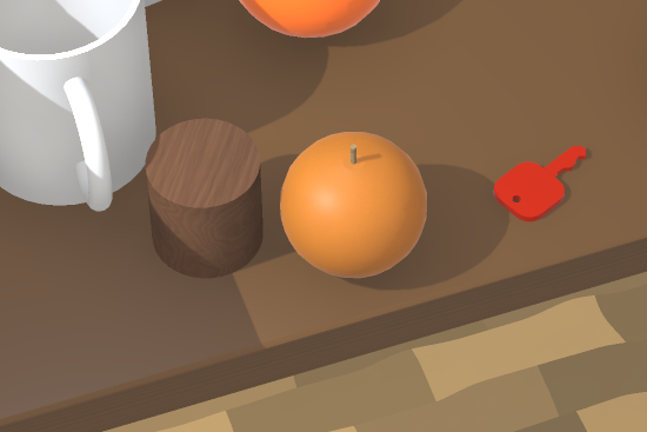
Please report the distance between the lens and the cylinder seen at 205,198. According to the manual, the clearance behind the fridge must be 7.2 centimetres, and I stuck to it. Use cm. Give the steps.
Real span ≈ 4.7 cm
Opposite edges: (148, 202), (260, 194)
Span in pixels = sqrt((260 - 148)^2 + (202 - 194)^2) = 112 px
Focal length ≈ 2680 px
Distance = focal length * real span / span in pixels = 2680 * 4.7 / 112 = 112.5 cm
